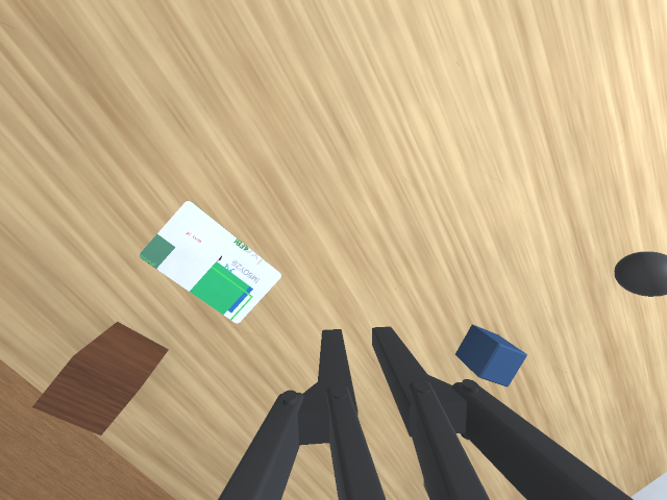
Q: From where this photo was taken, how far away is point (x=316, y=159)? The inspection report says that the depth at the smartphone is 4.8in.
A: 7.4in
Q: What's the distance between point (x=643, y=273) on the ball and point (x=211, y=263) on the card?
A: 14.7in
